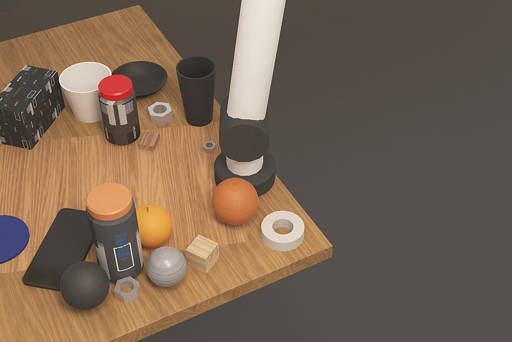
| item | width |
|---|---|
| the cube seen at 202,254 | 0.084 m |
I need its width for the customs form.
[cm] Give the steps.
Actual size ≈ 8.4 cm (from the question)
So the width is 8.4 cm.
